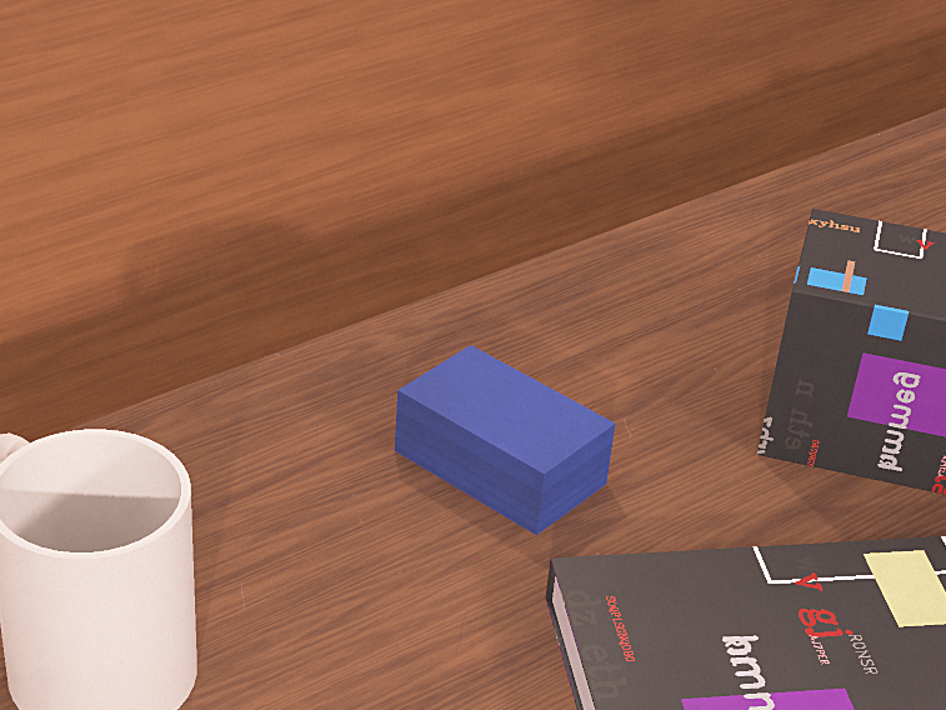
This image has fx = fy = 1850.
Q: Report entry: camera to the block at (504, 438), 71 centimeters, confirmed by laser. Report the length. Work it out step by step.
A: Distance from the camera ~ 71.0 cm (your figure)
Edge pixels: (409, 383), (595, 490)
Span in the image = sqrt((595 - 409)**2 + (490 - 383)**2) = 215 px
Physical span = distance from the camera * span in the image / focal length = 71.0 * 215 / 1850 = 8.3 cm
